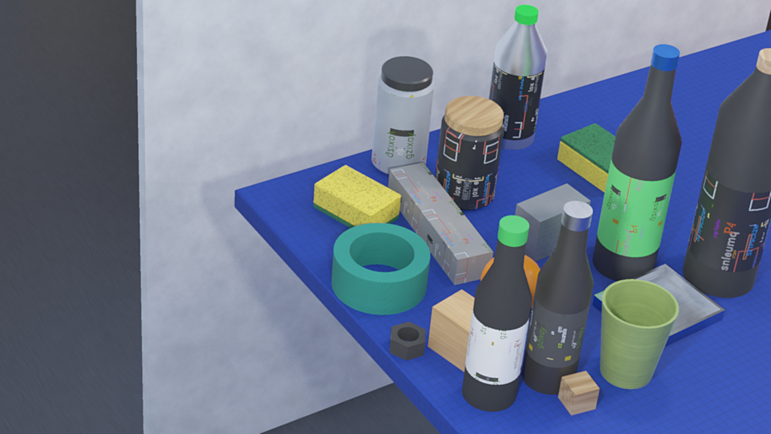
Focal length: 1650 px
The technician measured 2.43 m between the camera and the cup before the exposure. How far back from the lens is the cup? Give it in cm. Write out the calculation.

Distance = 243.0 cm, as given
So the depth is 243.0 cm.
